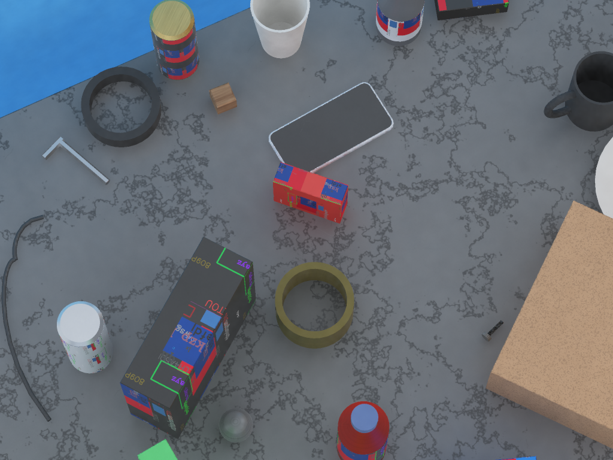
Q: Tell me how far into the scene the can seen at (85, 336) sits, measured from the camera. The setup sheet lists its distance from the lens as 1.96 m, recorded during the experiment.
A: 1.96 m from the camera.
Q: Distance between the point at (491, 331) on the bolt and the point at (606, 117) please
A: 0.23 m
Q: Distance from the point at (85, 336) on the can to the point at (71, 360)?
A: It comes to 0.08 m.
